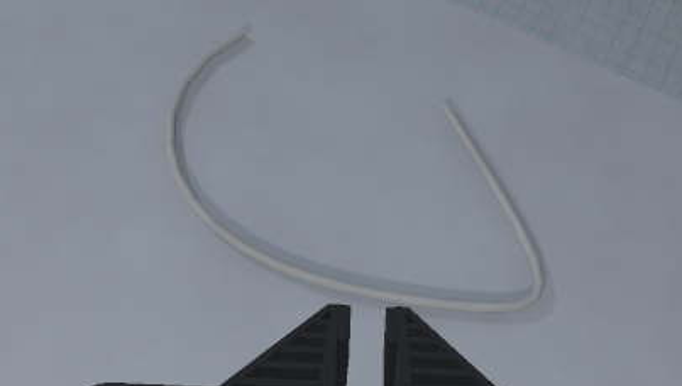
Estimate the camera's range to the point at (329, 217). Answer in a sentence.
The point at (329, 217) is at a depth of 36.6 cm.

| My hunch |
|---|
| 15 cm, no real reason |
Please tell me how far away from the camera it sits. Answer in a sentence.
The depth at the point at (329, 217) is 36.6 cm.

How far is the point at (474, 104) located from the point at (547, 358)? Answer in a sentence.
Between the point at (474, 104) and the point at (547, 358), the distance is 17.4 cm.

